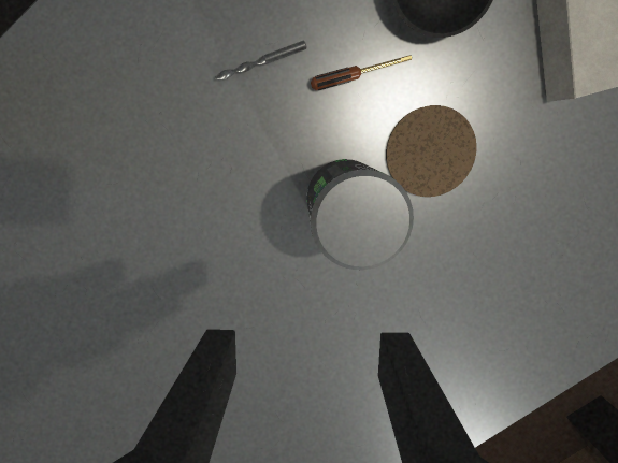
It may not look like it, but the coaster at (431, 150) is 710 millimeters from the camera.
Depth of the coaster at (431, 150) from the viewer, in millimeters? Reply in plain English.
That's 710 millimeters.
